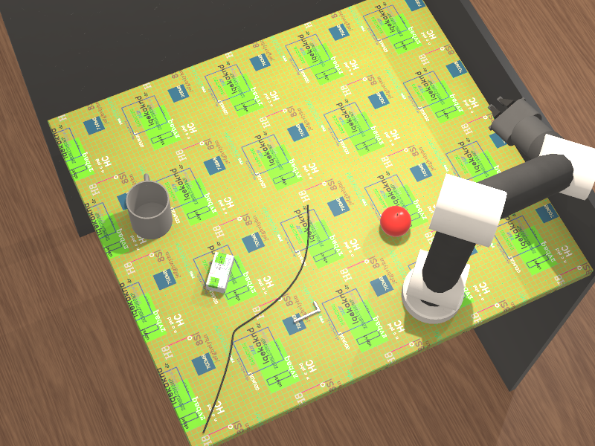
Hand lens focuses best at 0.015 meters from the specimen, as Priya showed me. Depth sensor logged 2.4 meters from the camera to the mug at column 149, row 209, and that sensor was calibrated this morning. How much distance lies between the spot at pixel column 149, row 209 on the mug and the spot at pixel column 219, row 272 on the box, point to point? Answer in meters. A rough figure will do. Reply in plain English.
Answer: Straight line: 0.2 meters.
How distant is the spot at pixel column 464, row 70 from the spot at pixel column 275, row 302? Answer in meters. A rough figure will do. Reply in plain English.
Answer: I get 0.7 meters.
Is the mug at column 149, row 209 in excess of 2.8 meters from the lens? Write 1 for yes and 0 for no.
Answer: 0
